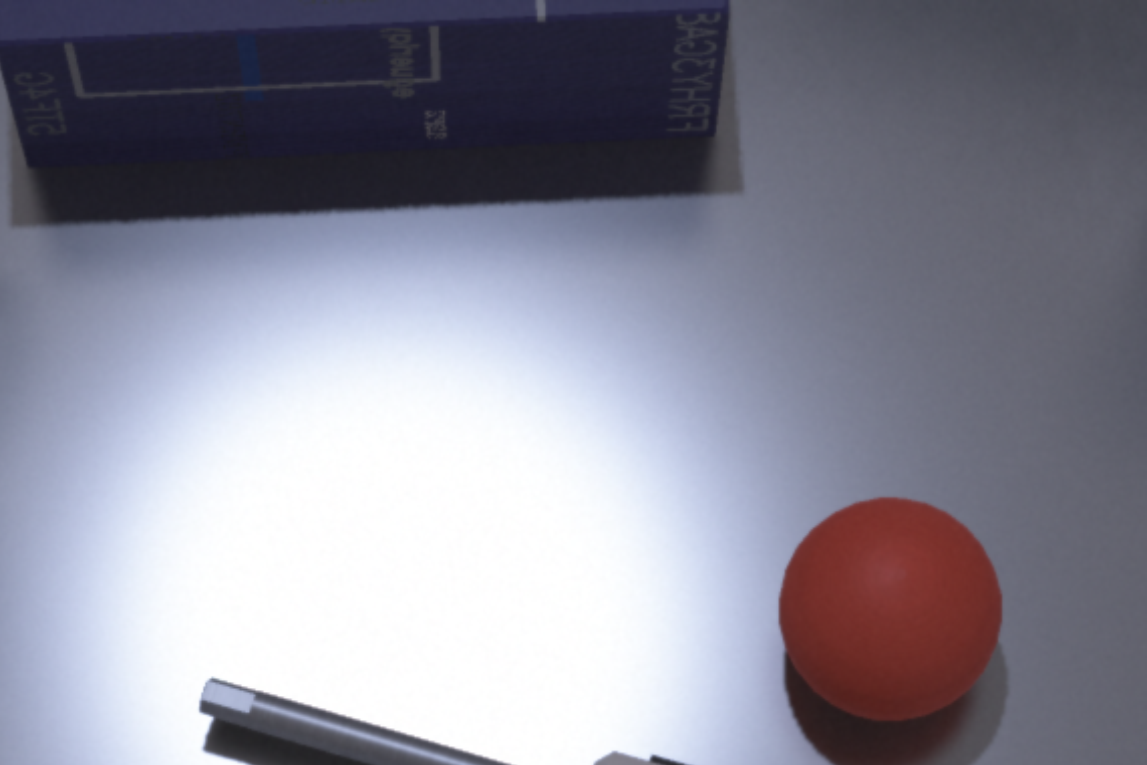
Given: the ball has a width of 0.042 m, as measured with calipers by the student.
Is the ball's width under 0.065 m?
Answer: Yes.
